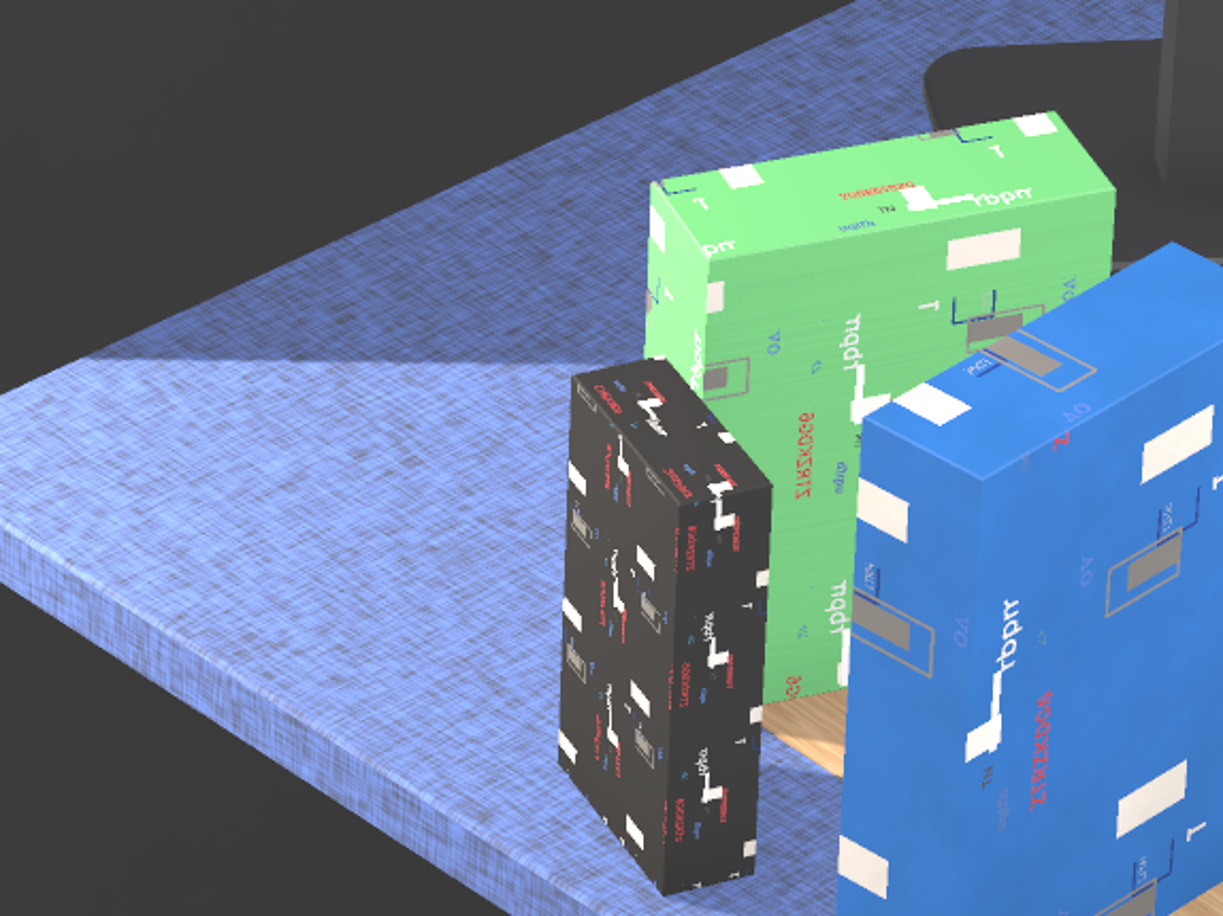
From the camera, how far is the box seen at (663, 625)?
About 13.3 ft
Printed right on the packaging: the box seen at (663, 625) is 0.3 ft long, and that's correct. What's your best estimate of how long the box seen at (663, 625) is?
0.3 ft
